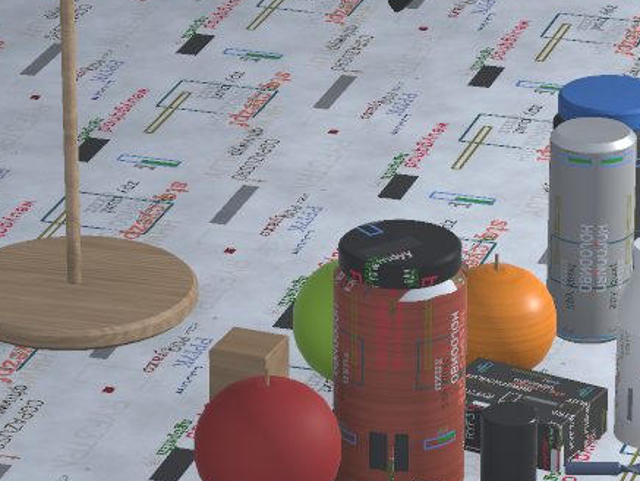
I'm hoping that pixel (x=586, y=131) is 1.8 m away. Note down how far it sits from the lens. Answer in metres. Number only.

2.39

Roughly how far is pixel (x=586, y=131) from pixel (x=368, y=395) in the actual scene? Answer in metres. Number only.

0.29

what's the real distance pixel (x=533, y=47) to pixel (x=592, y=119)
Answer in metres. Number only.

0.52

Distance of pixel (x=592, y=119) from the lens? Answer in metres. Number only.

2.41

